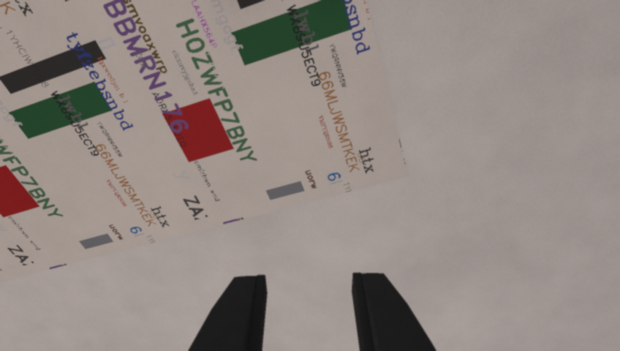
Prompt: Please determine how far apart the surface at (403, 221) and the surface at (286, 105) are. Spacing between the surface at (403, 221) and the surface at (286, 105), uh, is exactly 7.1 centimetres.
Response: 7.1 centimetres

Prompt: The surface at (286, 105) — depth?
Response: 14.1 centimetres

